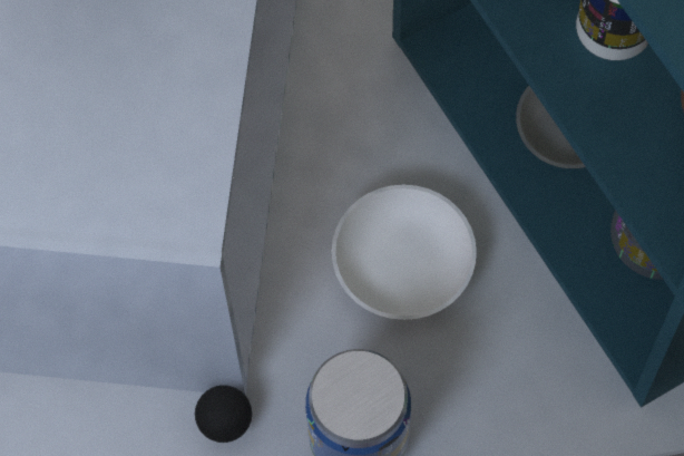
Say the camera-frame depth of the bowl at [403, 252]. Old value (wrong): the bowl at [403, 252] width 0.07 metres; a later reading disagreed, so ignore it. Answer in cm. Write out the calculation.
Real size ≈ 10.3 cm
Edges: (332, 252), (476, 252)
Apparent size = 476 - 332 = 144 px
Focal length ≈ 1950 px
Distance = focal length × real size / apparent size = 1950 × 10.3 / 144 = 139.5 cm
